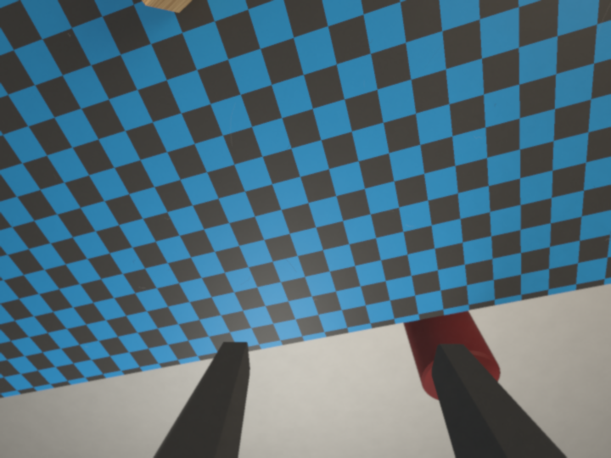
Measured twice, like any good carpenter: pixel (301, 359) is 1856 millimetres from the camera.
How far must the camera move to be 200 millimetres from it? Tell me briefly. Going by the figure you gave, it's 1656 millimetres.
